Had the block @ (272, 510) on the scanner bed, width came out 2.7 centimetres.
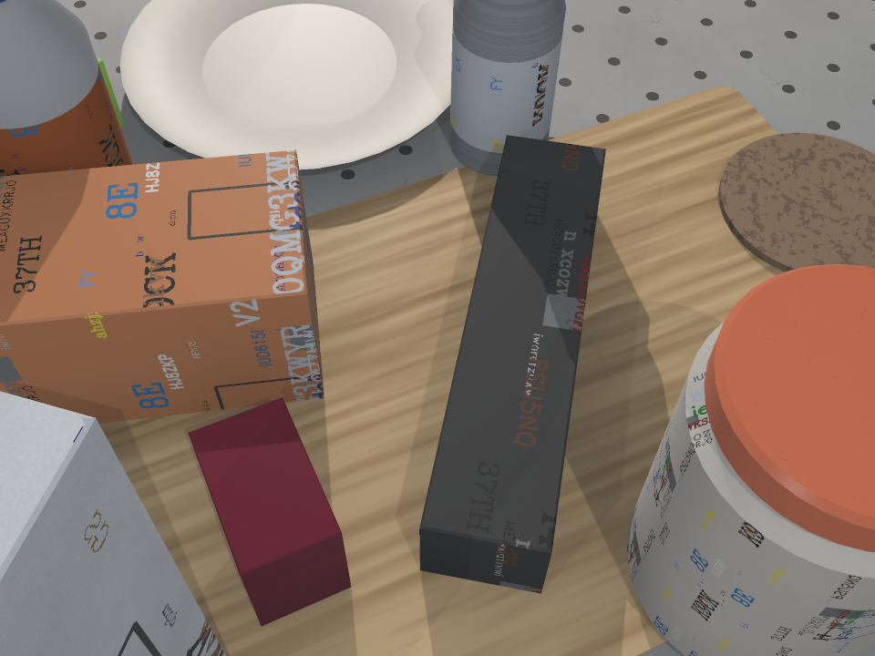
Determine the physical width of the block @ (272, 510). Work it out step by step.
Physical span = 2.7 cm, as given
There's nothing to calculate: the width is 2.7 cm.
